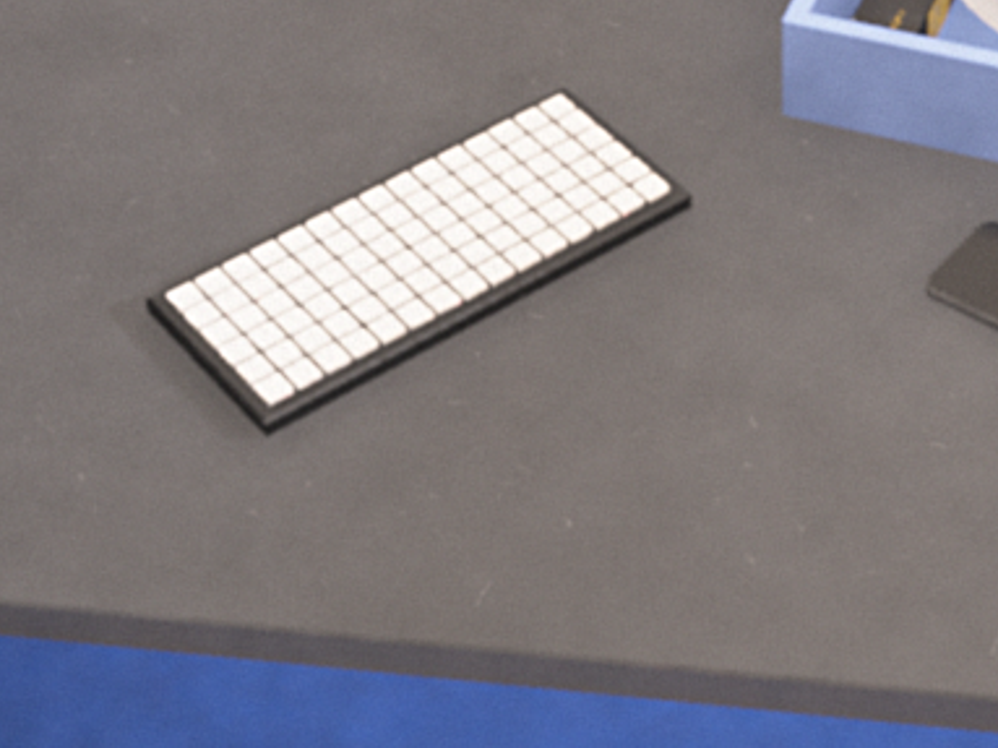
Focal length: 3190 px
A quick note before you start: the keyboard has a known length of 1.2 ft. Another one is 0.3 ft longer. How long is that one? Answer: 1.5 ft
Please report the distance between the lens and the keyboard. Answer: 7.5 ft
